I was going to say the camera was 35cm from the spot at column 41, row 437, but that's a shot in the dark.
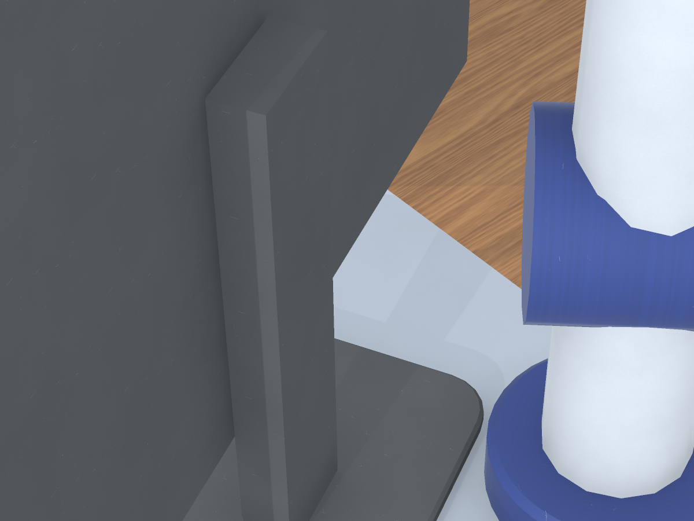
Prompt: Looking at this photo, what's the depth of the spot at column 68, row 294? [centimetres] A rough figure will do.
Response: About 59cm from the camera.

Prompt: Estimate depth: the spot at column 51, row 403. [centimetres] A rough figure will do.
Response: Roughly 60cm from the viewpoint.

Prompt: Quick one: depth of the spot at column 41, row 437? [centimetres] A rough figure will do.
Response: I'd estimate 60cm.

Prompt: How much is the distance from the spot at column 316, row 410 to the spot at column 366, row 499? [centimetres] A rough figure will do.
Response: It's about 7cm.

